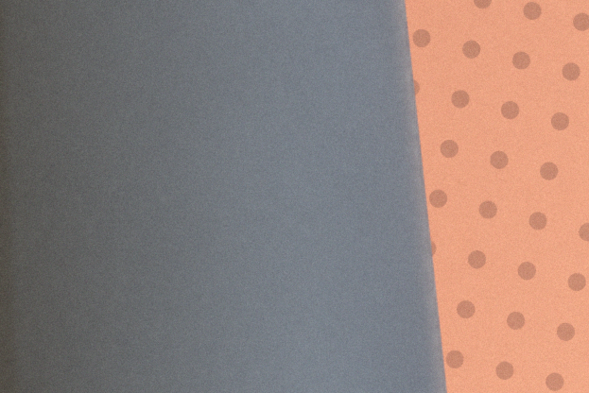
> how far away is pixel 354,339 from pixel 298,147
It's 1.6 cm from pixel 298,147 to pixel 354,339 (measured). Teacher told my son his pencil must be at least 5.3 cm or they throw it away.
1.6 cm.
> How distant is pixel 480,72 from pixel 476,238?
4.5 cm.
